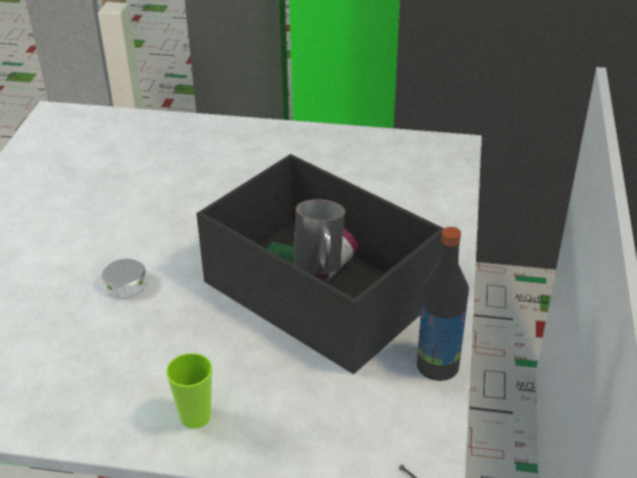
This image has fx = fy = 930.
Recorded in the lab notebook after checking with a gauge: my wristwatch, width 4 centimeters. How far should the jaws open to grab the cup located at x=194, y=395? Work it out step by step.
Distance from the camera ≈ 149.5 cm
Edge pixels: (171, 390), (211, 390)
Apparent size = 211 - 171 = 40 px
Physical size = distance from the camera × apparent size / focal length = 149.5 × 40 / 930 = 6.4 cm
